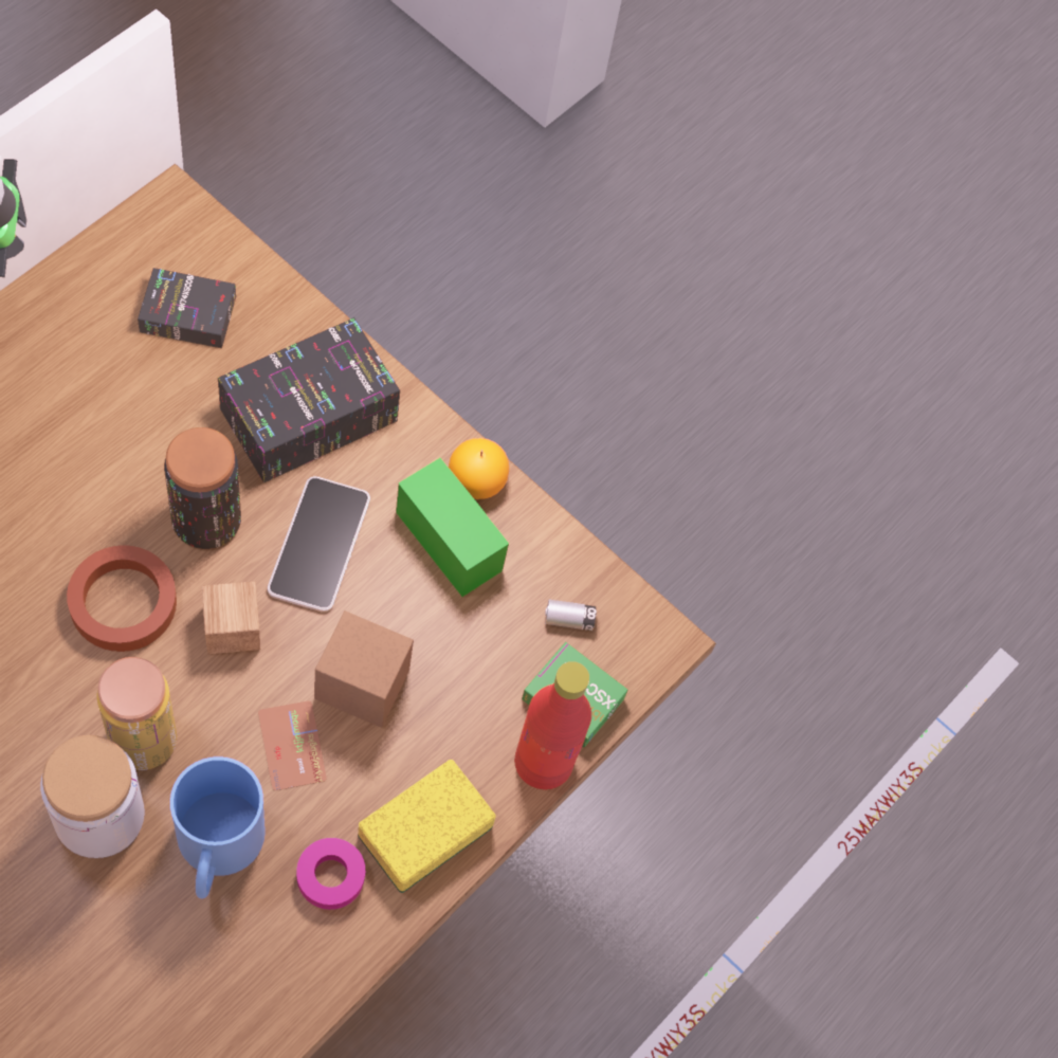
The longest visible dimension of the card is 0.08 m.
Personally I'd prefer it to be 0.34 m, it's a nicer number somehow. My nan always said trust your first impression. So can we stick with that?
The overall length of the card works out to 0.08 m.
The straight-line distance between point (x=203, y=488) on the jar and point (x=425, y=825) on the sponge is 0.39 m.
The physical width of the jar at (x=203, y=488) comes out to 0.07 m.
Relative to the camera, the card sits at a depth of 1.89 m.
